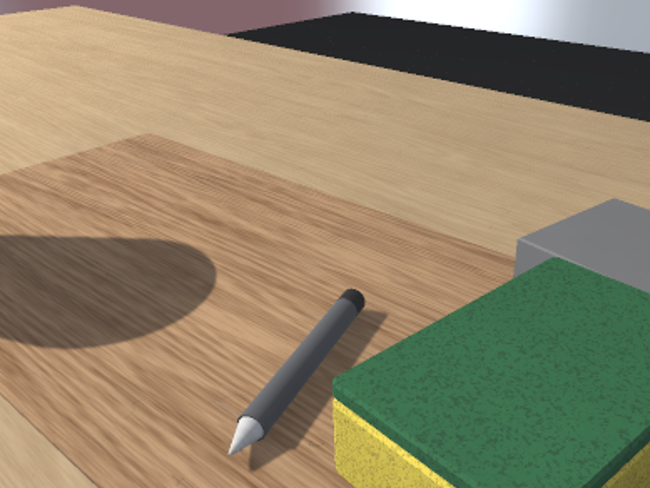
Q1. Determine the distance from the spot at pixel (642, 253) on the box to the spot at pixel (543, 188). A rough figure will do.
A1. Around 5 inches.

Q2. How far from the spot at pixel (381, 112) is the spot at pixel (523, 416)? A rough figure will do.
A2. That's roughly 16 inches.

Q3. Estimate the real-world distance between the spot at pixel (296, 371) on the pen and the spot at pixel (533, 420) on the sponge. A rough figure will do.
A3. 4 inches

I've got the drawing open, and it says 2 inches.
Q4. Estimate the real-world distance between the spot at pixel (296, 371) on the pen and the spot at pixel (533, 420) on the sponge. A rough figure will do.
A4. 2 inches, going by the figure you gave.

